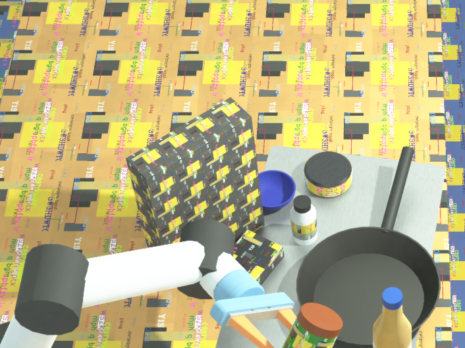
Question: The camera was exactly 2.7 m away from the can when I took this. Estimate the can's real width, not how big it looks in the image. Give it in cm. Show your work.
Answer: Distance = 270.0 cm, as given
Edges: (304, 174), (352, 174)
Size in pixels = 352 - 304 = 48 px
Focal length: about 1330 px
Physical size = distance * size in pixels / focal length = 270.0 * 48 / 1330 = 9.7 cm
